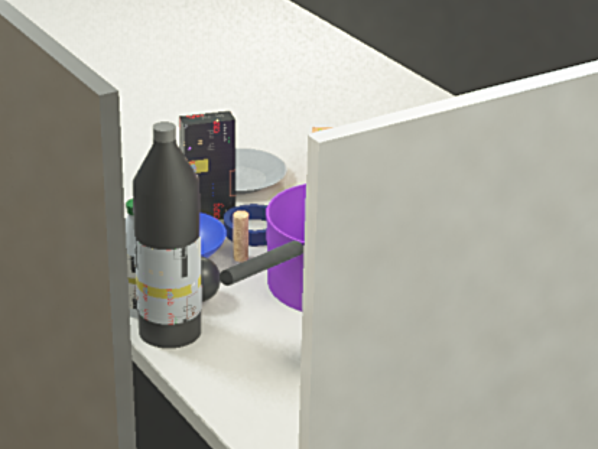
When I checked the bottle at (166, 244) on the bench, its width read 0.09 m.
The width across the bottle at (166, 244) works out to 0.09 m.
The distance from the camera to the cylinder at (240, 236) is 2.22 m.
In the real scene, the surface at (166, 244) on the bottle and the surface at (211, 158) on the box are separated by 0.39 m, point to point.
